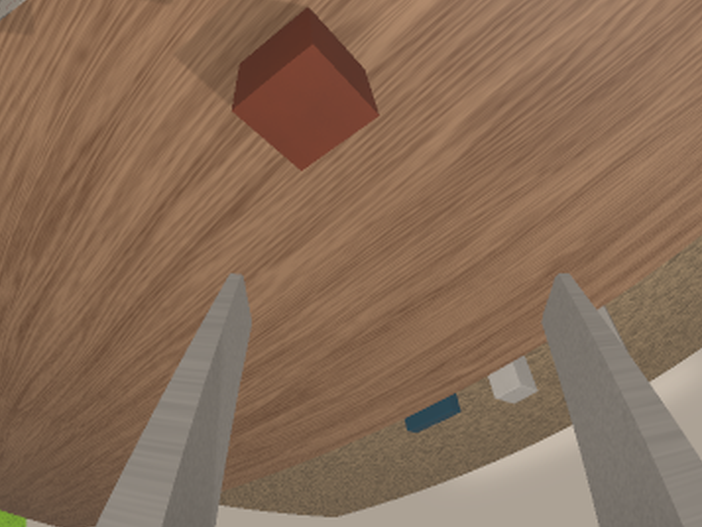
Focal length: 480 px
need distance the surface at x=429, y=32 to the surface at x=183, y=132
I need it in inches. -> 5.4
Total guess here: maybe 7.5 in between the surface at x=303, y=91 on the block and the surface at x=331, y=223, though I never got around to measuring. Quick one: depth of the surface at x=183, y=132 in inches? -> 9.4
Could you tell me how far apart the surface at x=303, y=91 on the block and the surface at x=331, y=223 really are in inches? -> 5.1
